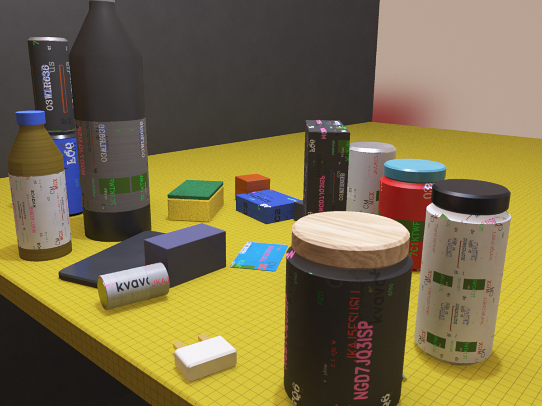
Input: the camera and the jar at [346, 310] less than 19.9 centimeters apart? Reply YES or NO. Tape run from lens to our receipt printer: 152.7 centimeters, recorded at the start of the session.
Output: NO
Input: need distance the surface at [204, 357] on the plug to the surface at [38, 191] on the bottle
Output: 31.5 centimeters
